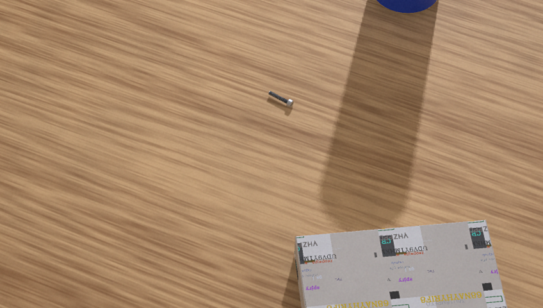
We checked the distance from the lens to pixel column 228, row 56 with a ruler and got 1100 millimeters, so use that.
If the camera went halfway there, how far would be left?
550 millimeters
